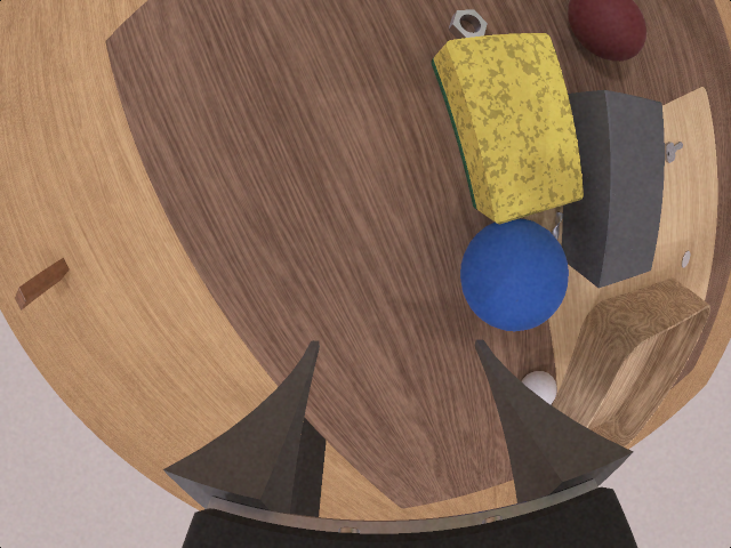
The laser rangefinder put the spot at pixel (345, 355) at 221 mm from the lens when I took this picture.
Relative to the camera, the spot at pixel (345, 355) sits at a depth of 221 mm.
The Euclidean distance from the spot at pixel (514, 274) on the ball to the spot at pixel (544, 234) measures 30 mm.
